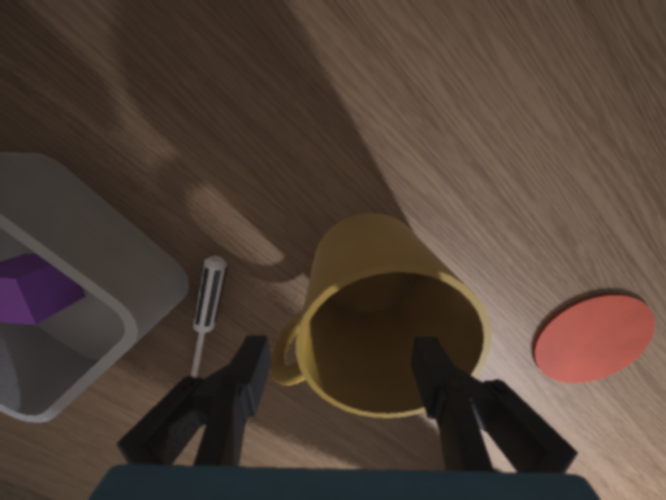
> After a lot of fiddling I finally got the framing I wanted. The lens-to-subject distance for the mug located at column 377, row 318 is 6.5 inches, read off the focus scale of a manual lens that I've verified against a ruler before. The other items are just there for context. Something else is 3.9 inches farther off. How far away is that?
10.4 inches
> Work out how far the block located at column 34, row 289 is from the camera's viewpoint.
5.6 inches
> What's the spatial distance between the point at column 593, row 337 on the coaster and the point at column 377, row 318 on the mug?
6.4 inches
